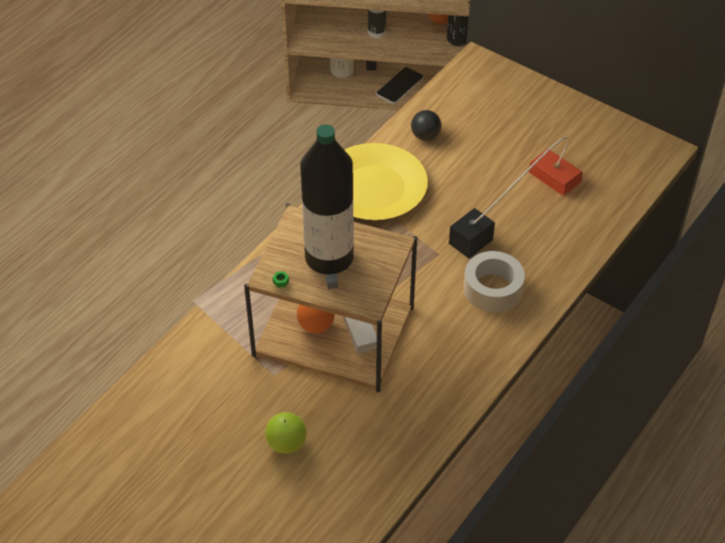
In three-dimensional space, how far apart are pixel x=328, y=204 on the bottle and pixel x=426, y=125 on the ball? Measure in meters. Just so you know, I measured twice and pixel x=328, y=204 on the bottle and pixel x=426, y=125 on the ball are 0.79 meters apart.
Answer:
0.79
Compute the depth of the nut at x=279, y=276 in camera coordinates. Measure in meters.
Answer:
2.74
